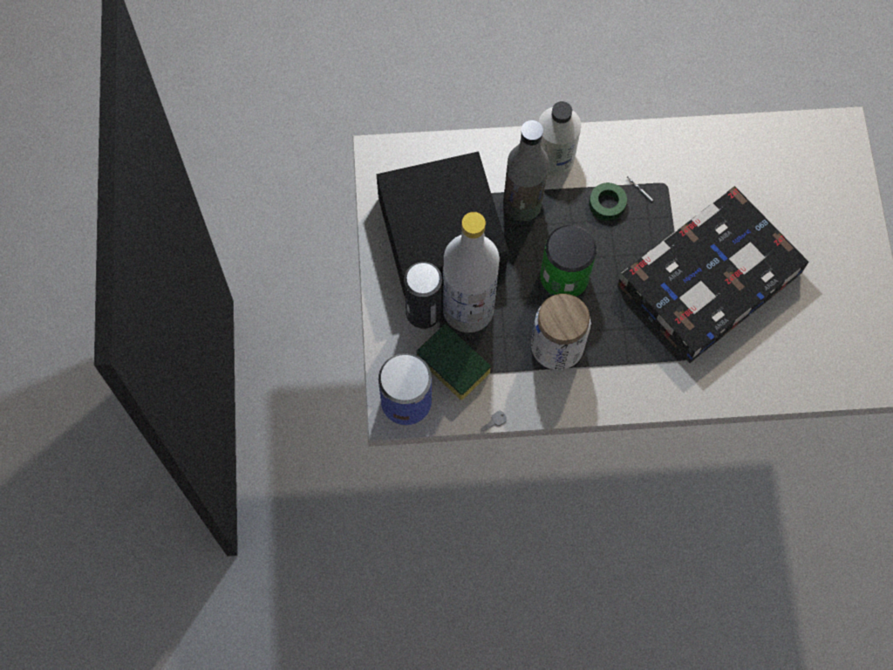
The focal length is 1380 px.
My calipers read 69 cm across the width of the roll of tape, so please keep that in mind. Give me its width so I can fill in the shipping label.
That 69 cm doesn't fit this picture. I'd estimate 5 cm.

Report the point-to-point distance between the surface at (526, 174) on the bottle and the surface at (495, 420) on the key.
36 cm

